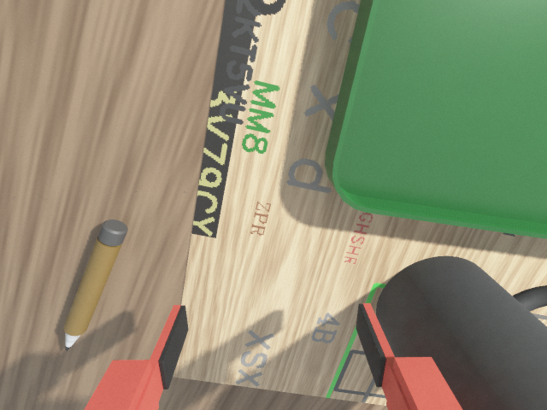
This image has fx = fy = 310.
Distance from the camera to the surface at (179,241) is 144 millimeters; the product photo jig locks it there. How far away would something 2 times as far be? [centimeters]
28.8 centimeters

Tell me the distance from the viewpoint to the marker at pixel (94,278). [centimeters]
about 13.9 centimeters

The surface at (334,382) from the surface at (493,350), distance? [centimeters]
about 10.4 centimeters

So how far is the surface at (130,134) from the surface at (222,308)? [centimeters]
about 9.4 centimeters

